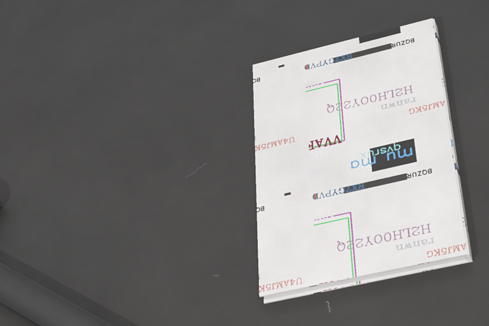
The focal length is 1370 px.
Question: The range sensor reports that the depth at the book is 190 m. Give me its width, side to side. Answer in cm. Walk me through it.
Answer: 190 m can't be right, so I'll go by the picture.
Distance from the camera ≈ 94.0 cm
Opposite edges: (256, 174), (454, 144)
Span in the image = sqrt((454 - 256)^2 + (174 - 144)^2) = 200 px
Real span = distance from the camera * span in the image / focal length = 94.0 * 200 / 1370 = 13.7 cm
